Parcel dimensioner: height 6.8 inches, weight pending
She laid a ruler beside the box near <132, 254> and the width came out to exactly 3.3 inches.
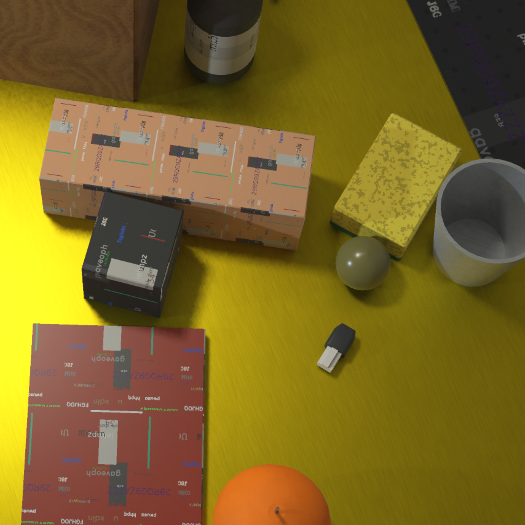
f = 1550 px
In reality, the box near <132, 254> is 3.3 inches wide.
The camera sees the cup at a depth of 61.4 inches.
